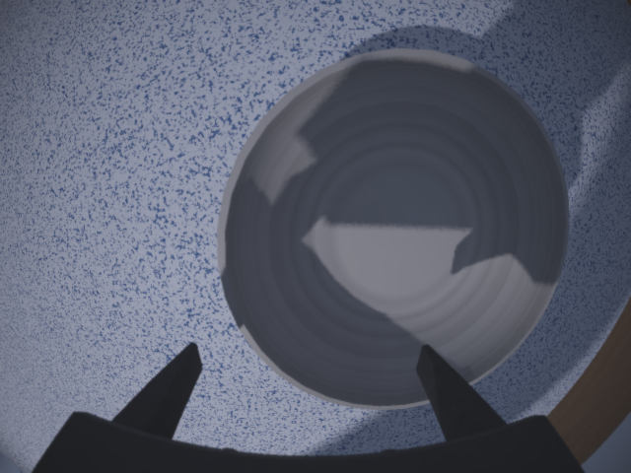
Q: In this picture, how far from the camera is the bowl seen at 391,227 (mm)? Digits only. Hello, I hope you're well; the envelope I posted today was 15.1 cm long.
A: 133
